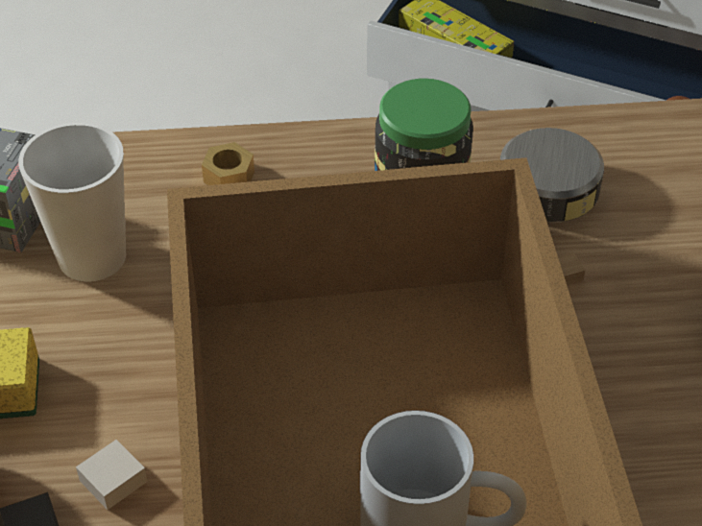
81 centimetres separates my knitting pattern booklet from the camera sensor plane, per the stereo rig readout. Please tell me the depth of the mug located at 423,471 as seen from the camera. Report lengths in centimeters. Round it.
90 centimetres
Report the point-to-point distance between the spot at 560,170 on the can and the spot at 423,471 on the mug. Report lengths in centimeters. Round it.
31 centimetres
